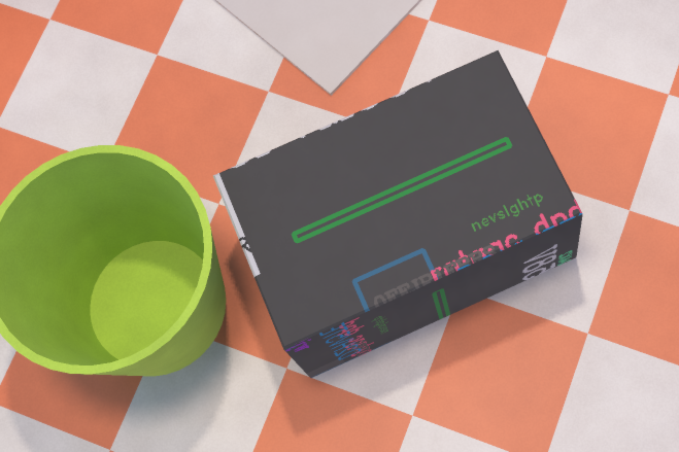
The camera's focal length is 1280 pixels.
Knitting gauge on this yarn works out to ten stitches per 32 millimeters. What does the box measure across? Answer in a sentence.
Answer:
In reality, the box is 118 millimeters wide.
